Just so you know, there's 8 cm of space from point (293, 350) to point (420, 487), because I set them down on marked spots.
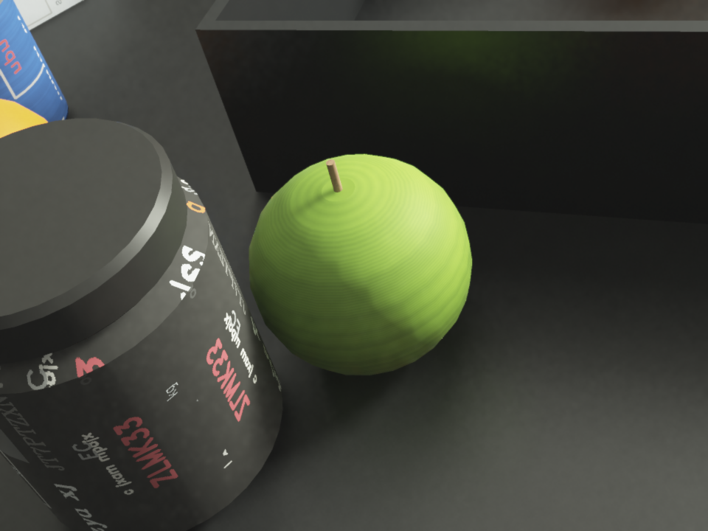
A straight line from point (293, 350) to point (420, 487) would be 8 cm long.
